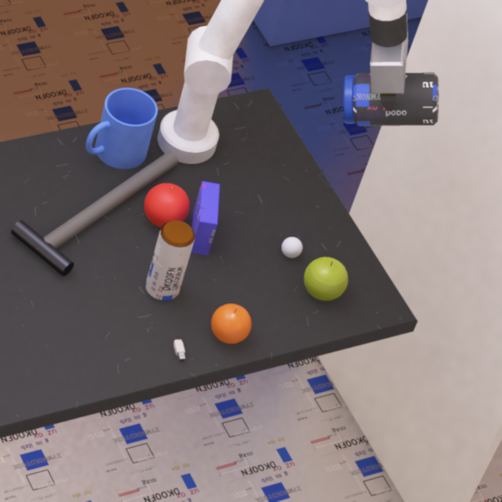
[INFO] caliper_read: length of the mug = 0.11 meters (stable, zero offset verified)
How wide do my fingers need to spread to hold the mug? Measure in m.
0.07

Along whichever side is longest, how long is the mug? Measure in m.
0.11

